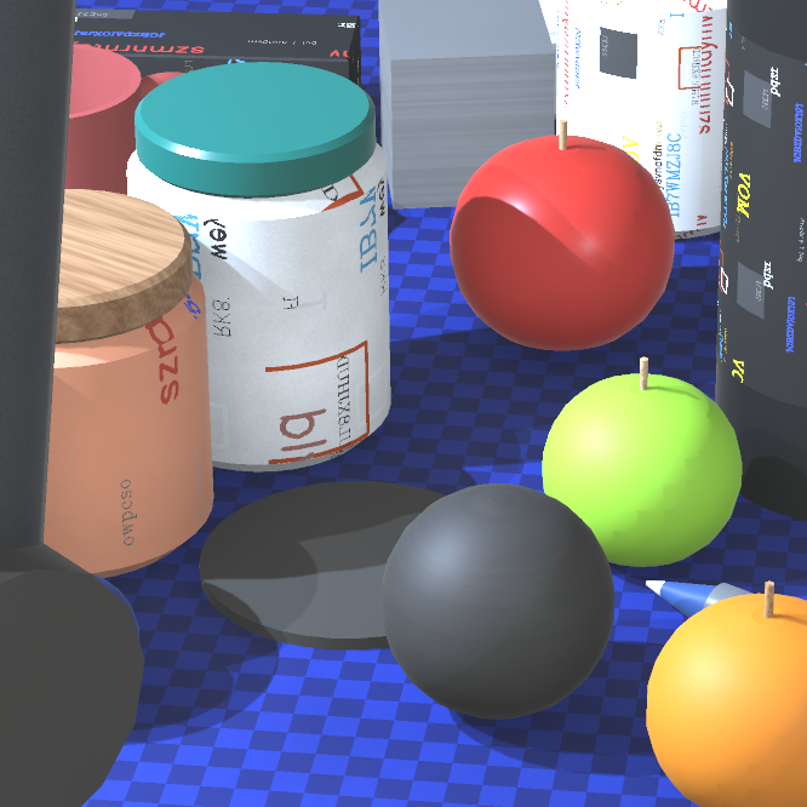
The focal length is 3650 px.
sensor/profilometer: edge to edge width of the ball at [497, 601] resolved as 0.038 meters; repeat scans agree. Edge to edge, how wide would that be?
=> 0.038 meters
